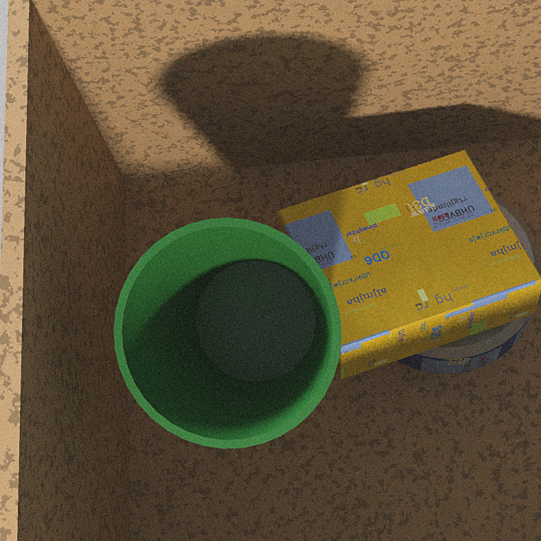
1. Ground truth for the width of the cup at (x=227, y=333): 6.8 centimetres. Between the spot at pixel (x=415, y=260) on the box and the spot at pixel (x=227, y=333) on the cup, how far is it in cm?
7.2 cm
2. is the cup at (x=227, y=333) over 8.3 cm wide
No
